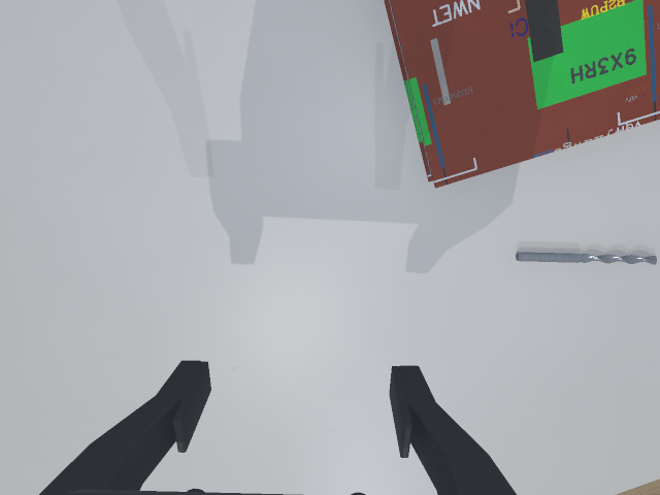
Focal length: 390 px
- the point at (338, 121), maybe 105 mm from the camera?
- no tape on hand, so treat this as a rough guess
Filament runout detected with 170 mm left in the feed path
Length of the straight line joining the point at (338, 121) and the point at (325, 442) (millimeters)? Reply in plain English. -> Roughly 169 mm.
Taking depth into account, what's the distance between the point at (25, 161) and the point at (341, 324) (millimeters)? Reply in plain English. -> About 156 mm.
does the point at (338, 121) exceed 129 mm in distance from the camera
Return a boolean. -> true
